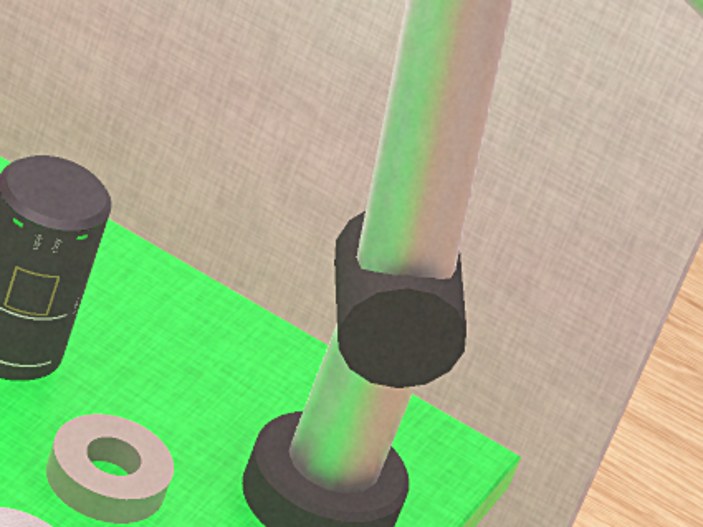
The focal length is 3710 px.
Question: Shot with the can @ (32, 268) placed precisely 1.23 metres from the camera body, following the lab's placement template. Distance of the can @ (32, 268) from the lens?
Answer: 1.23 metres from the camera.

